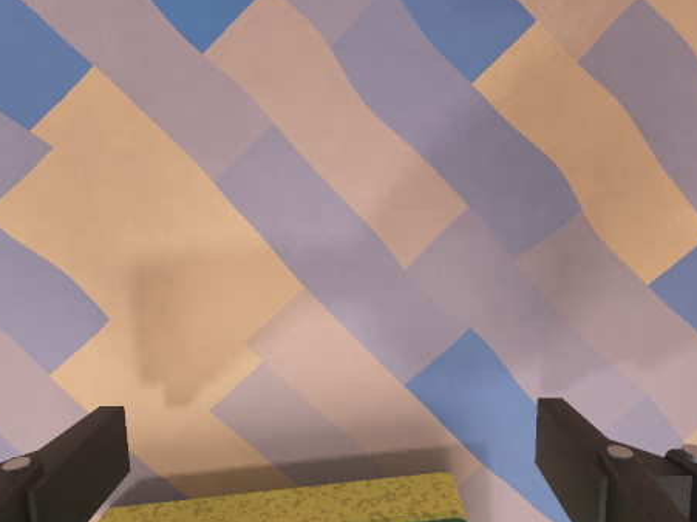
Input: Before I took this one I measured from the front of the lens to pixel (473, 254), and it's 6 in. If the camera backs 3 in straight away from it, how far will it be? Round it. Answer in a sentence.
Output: Going by the figure you gave, it's 9 in.
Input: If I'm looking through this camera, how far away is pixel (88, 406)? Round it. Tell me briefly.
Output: 6 in from the camera.
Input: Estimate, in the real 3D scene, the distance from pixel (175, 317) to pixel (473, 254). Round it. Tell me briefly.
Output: 4 in
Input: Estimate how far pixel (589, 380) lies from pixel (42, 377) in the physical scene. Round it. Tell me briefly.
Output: 7 in
